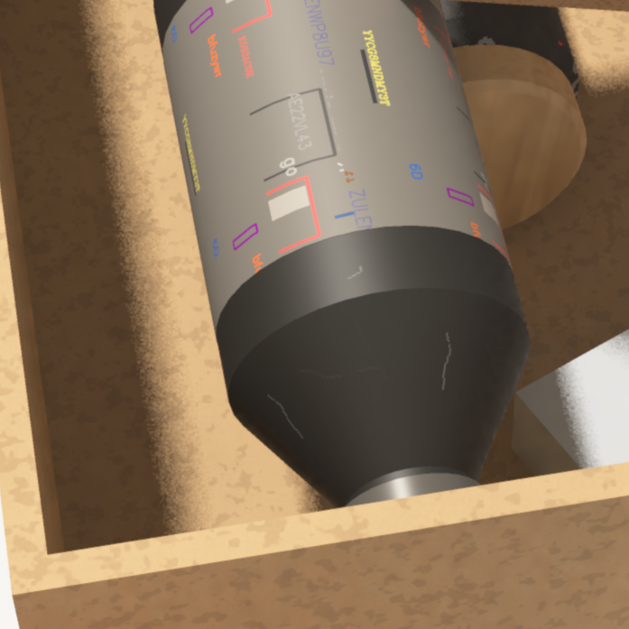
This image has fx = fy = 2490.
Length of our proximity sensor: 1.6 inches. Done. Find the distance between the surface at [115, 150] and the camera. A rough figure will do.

Close to 25 inches.

